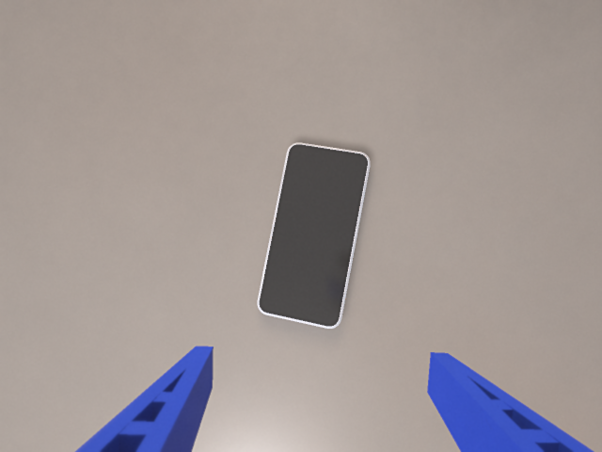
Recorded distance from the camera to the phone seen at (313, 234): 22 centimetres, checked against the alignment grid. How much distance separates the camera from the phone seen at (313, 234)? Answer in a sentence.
It's 22 centimetres away.

